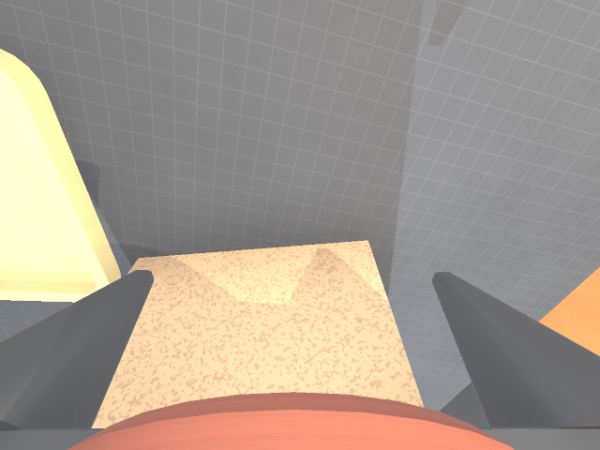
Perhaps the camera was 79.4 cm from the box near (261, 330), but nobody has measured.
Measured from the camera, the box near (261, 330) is 11.6 cm away.
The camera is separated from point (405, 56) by 10.9 cm.
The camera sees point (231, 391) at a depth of 9.7 cm.
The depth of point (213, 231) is 15.5 cm.
